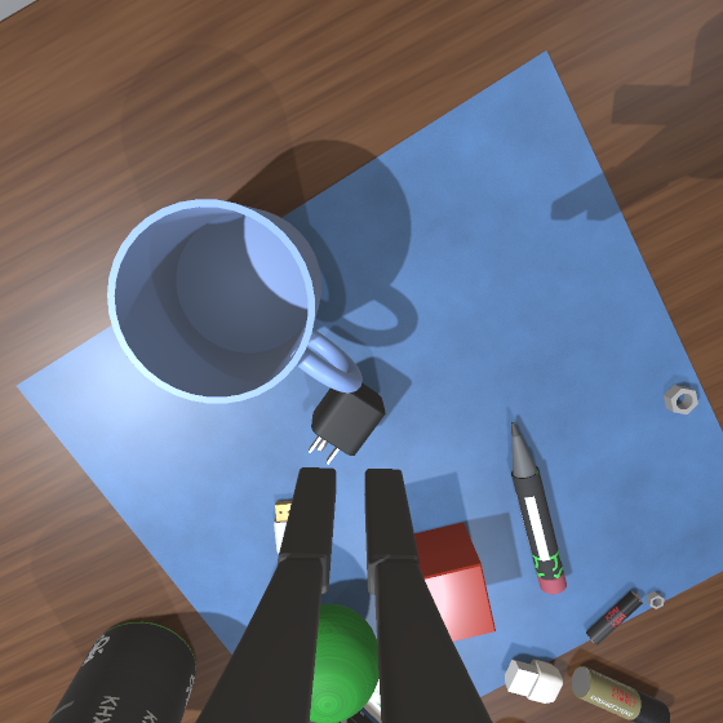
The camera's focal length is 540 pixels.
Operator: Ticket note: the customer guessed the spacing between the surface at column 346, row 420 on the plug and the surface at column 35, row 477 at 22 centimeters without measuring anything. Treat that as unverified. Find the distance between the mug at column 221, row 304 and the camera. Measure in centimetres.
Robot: 32.1 centimeters
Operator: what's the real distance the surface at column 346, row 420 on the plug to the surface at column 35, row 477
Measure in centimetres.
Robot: 20.8 centimeters
